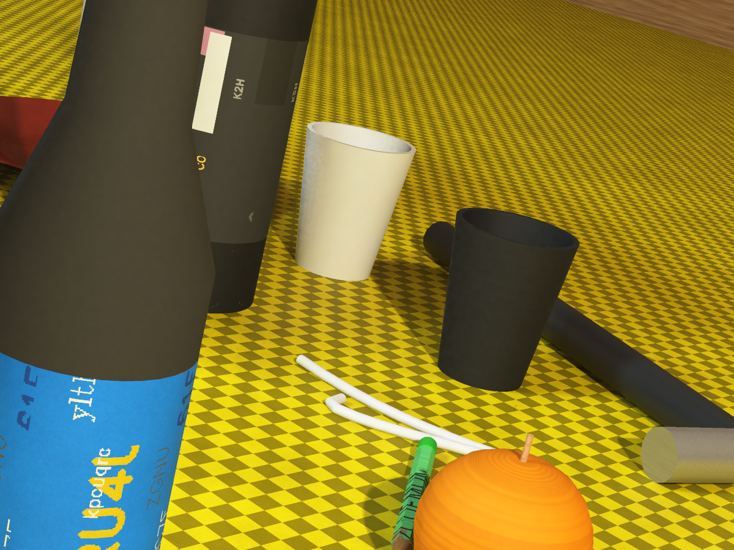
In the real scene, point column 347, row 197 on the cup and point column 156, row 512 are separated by 49 centimetres, point to point.
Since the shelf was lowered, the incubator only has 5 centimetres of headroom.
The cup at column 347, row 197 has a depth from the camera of 87 centimetres.
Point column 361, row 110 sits 147 centimetres from the camera.
